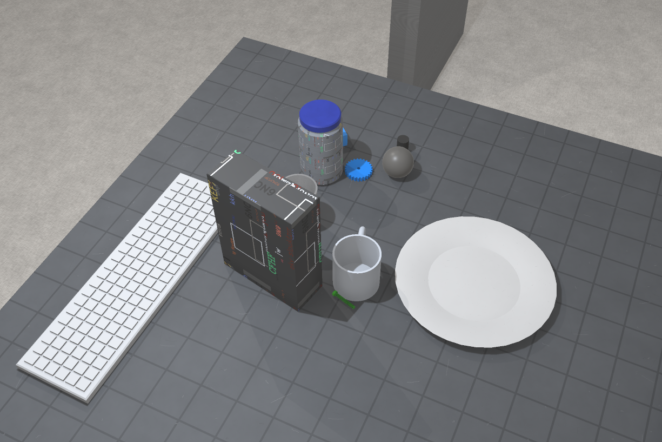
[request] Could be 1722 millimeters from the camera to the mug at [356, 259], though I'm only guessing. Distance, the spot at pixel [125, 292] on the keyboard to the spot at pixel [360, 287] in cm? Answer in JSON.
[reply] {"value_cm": 37.1}
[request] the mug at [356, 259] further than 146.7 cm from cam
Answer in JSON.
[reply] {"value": false}
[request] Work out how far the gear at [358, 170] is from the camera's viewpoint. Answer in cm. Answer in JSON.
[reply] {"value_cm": 133.7}
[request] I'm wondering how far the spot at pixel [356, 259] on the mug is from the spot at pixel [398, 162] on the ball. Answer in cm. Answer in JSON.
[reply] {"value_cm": 20.5}
